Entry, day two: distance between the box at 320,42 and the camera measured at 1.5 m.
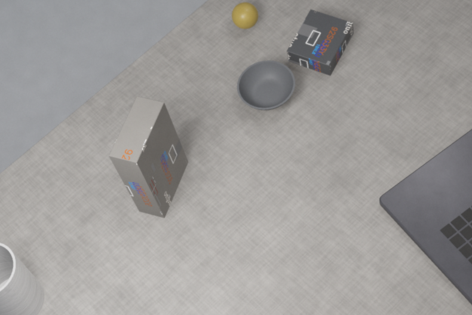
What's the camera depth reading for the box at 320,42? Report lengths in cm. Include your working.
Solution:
Depth = 150.0 cm (as stated)
Answer: 150.0 cm
